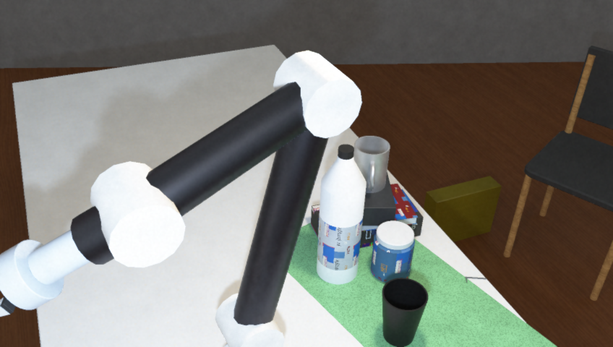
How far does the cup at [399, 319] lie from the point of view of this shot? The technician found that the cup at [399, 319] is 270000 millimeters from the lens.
270000 millimeters can't be right. It looks like about 1147 millimeters.
